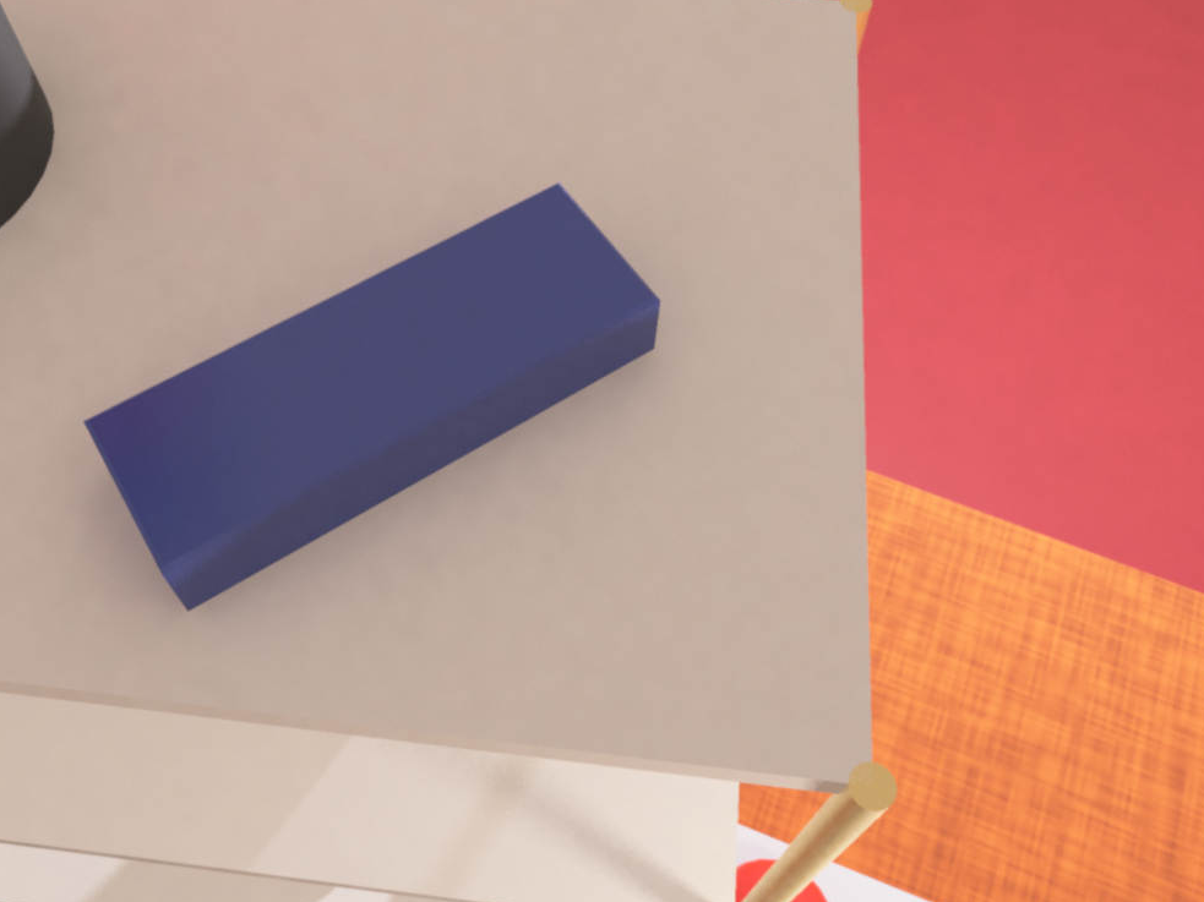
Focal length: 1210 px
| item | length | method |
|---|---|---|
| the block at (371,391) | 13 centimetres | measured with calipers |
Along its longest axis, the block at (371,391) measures 13 centimetres.
